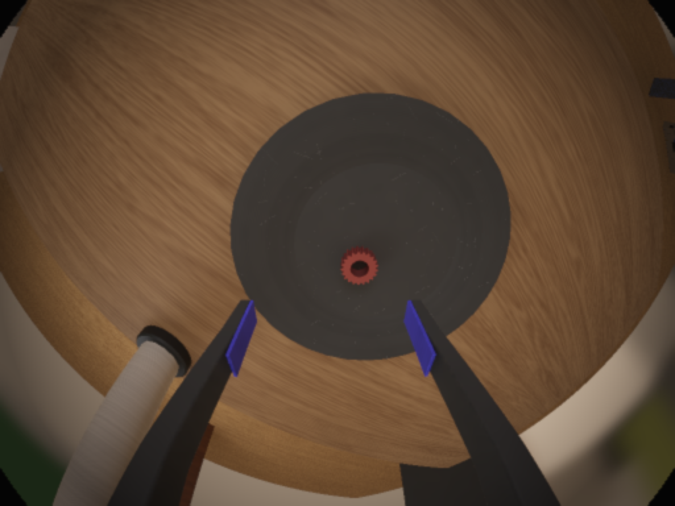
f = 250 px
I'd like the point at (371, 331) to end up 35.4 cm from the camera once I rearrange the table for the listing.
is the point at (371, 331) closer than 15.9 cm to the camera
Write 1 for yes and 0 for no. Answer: 0
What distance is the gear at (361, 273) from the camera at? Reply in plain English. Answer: 21.7 cm, roughly.
